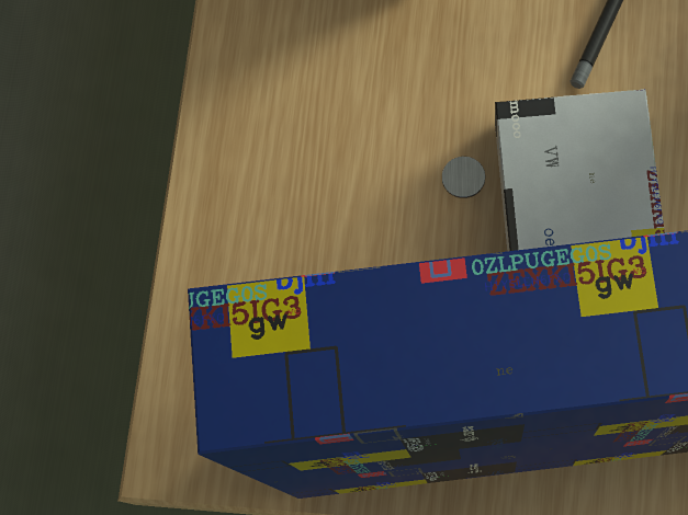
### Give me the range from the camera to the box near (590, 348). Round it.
34 cm

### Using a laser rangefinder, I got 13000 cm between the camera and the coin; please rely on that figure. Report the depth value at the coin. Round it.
I think there's been a mix-up: it looks like 54 cm, not 13000 cm.

